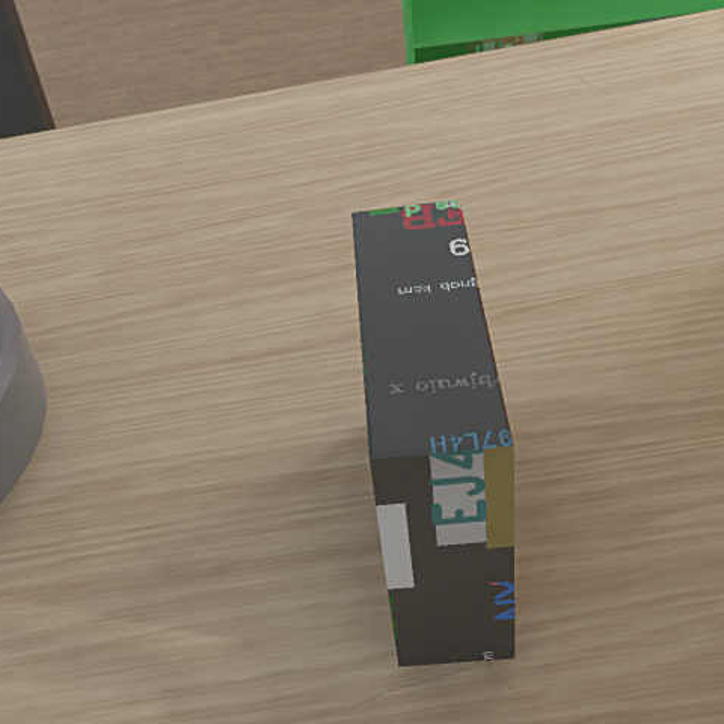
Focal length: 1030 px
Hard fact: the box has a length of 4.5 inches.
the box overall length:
4.5 inches.
